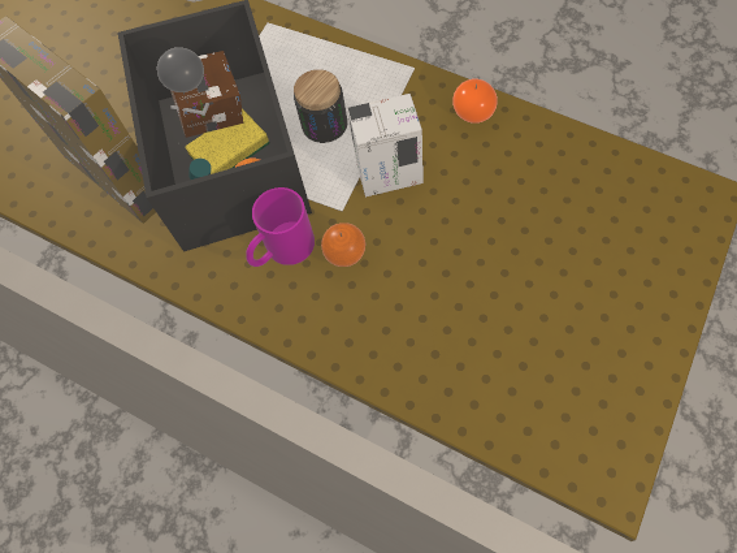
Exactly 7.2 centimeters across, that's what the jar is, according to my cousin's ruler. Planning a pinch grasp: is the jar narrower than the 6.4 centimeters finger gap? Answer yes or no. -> No.
